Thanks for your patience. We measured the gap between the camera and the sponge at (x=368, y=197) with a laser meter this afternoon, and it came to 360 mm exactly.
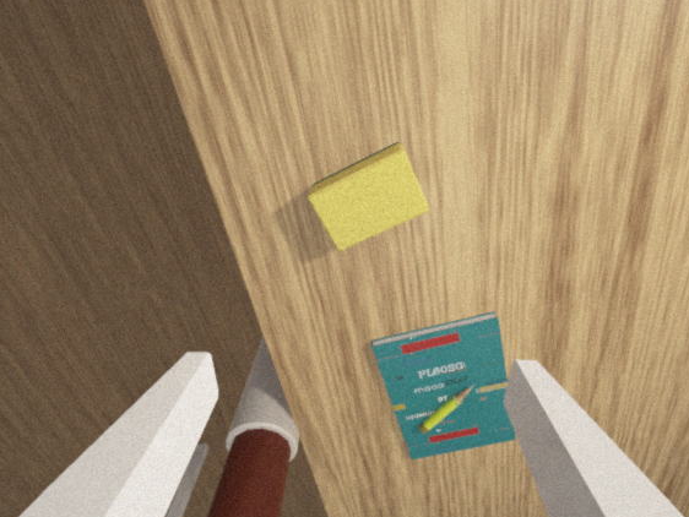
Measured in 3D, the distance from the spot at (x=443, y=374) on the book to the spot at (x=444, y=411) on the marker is 60 mm.
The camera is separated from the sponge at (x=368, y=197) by 360 mm.
